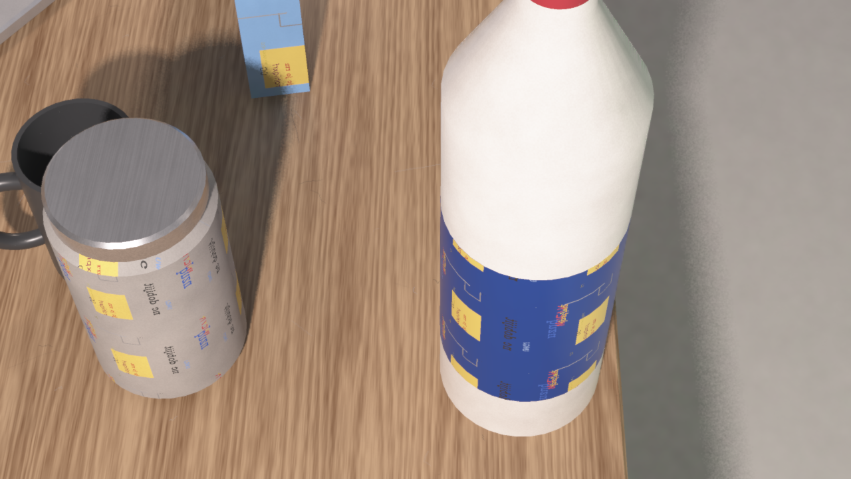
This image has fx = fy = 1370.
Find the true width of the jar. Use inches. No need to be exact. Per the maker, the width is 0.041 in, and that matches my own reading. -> That 0.041 in doesn't fit this picture. I'd estimate 3 in.
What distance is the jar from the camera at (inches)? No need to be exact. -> 25 in
